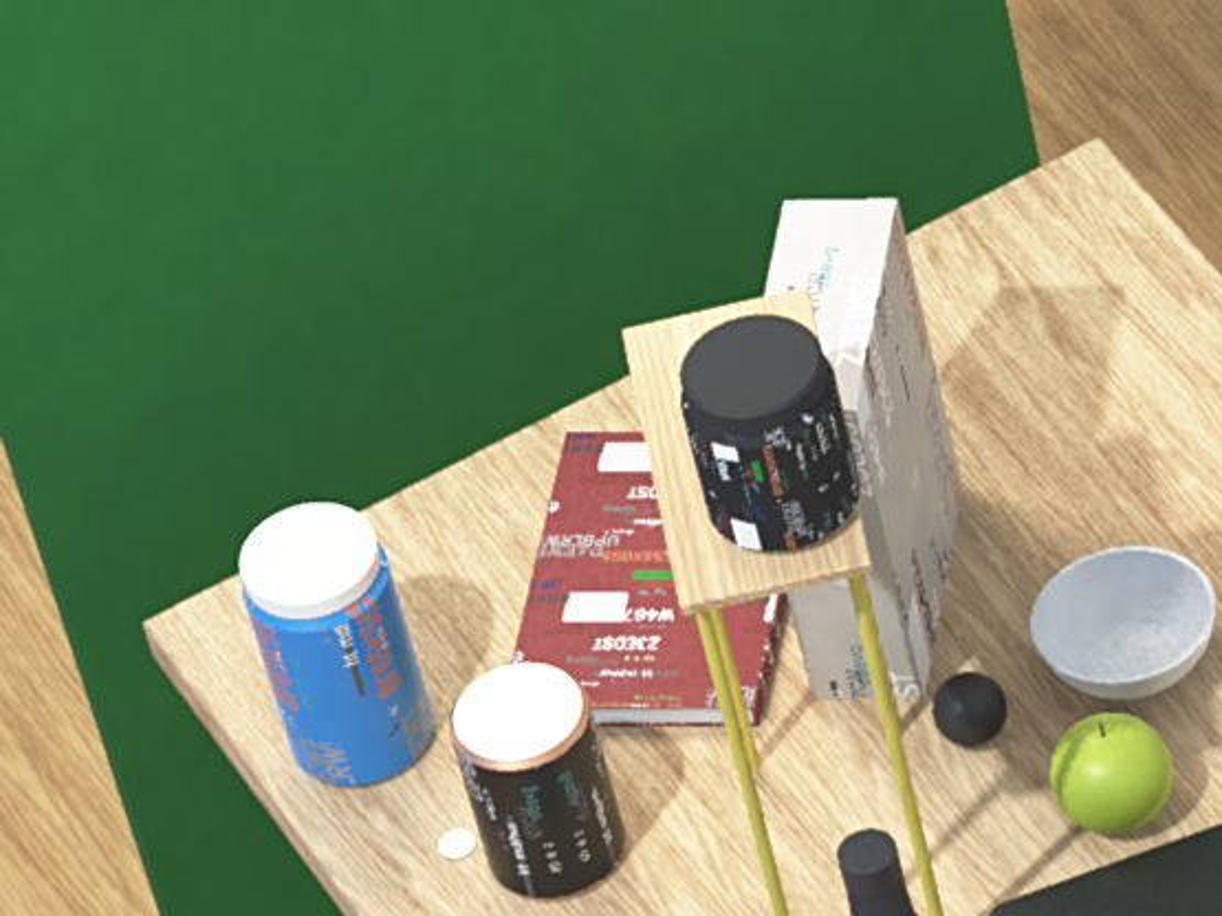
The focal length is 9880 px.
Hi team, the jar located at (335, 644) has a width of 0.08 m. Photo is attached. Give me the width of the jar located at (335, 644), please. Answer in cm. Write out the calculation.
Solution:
Physical span = 8.0 cm (your figure)
So the width is 8.0 cm.
